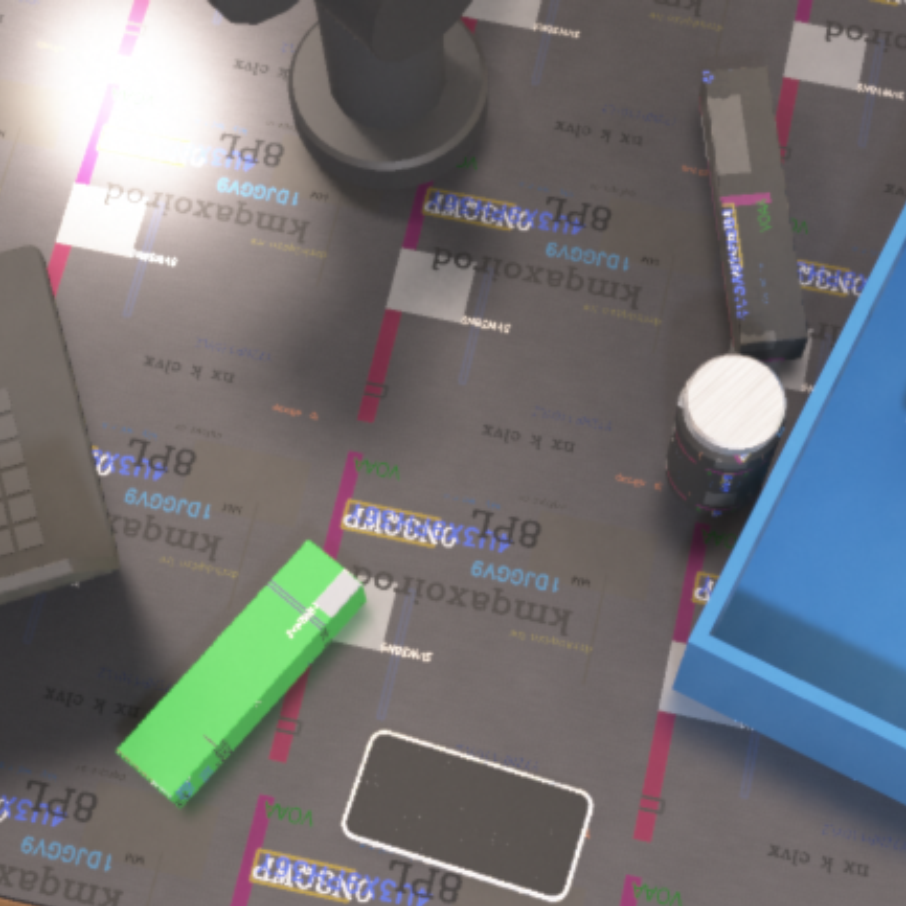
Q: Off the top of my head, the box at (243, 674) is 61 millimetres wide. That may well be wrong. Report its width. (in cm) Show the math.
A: Distance from the camera ≈ 117.0 cm
Edge pixels: (213, 644), (275, 700)
Size in pixels = √((275 − 213)² + (700 − 644)²) = 84 px
Focal length ≈ 1920 px
Physical size = distance from the camera × size in pixels ÷ focal length = 117.0 × 84 ÷ 1920 = 5.1 cm
